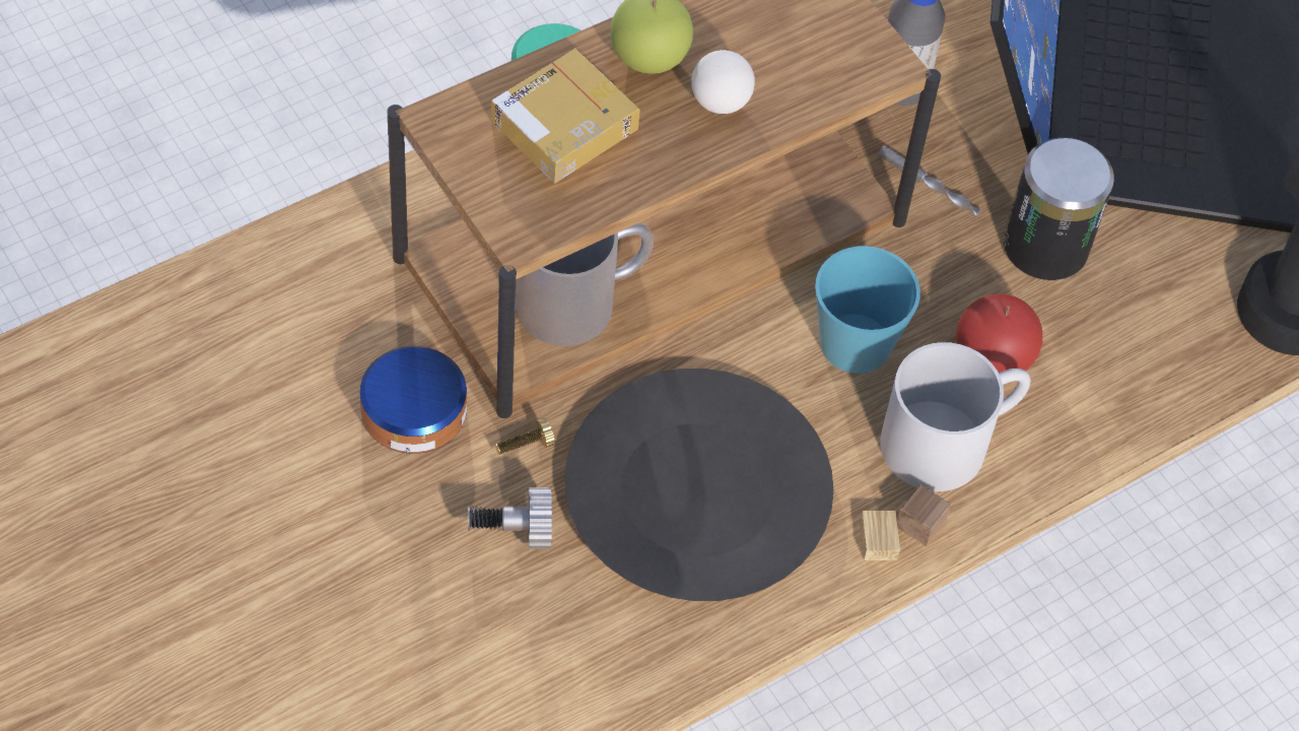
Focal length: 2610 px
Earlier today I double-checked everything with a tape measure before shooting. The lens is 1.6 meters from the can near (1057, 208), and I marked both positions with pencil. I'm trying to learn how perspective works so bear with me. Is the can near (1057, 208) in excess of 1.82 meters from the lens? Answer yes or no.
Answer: No.
